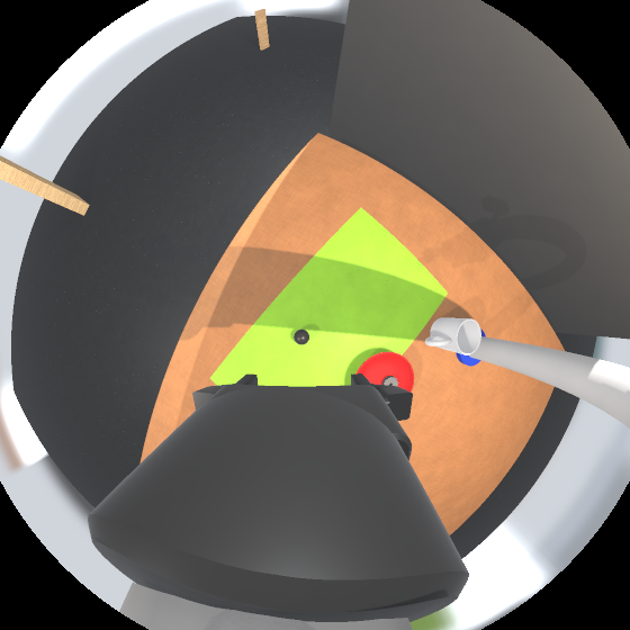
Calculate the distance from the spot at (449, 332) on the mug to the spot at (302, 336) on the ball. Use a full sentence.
The segment joining the spot at (449, 332) on the mug and the spot at (302, 336) on the ball has a length of 26.7 centimetres.

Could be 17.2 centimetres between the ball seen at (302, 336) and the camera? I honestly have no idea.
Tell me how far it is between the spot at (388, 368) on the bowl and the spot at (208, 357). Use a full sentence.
A string stretched from the spot at (388, 368) on the bowl to the spot at (208, 357) would measure 35.7 centimetres.

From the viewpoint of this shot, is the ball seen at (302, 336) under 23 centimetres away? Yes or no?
No.

